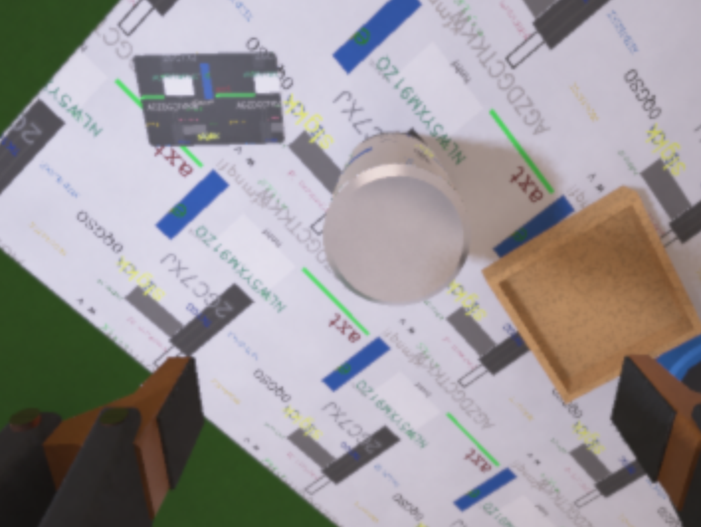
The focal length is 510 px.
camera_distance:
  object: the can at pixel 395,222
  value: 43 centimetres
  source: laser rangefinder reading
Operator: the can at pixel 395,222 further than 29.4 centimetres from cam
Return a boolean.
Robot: True
